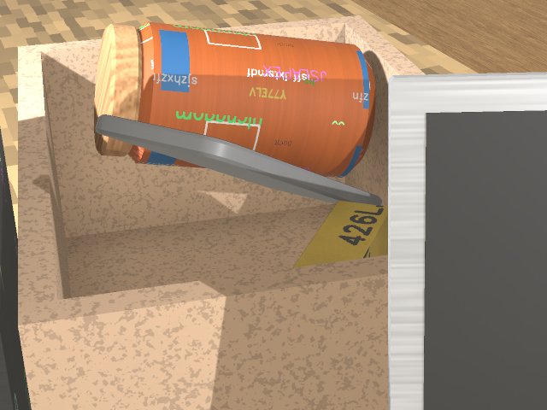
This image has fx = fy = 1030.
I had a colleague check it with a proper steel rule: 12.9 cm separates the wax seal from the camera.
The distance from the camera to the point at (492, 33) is 349.2 cm.
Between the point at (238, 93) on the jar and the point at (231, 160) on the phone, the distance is 11.4 cm.
